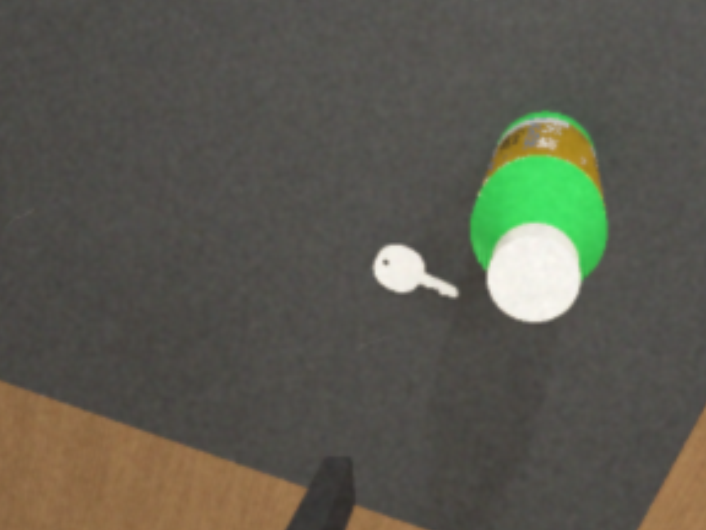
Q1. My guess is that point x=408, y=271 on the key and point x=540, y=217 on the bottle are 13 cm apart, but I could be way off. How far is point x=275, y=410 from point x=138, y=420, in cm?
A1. approximately 8.8 cm

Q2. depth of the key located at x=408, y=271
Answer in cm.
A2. approximately 41.8 cm

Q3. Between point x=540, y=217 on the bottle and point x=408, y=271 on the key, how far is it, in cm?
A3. approximately 16.7 cm

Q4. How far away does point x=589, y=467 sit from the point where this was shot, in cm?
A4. approximately 44 cm

